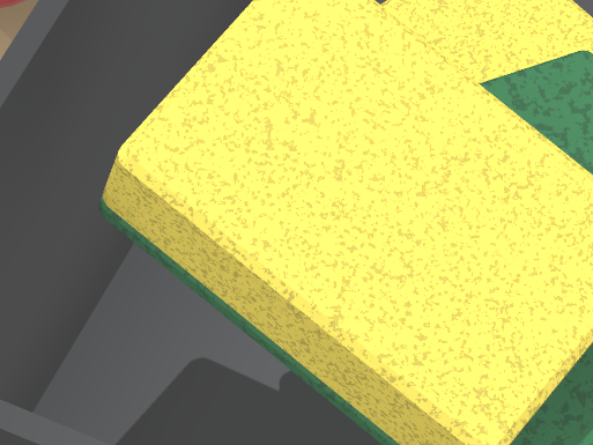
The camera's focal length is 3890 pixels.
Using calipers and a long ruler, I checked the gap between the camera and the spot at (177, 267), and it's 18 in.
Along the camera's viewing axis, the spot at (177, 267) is 18 in out.
